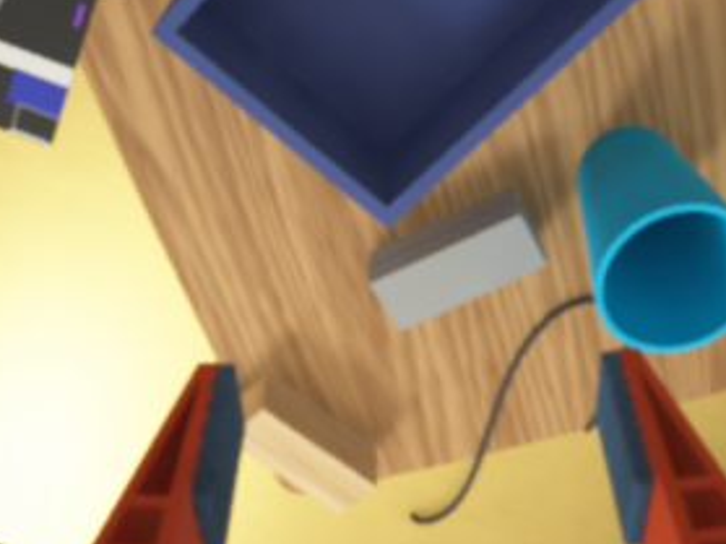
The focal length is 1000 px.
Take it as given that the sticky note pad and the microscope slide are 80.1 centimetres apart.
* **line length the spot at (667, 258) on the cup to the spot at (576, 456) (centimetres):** 16.7
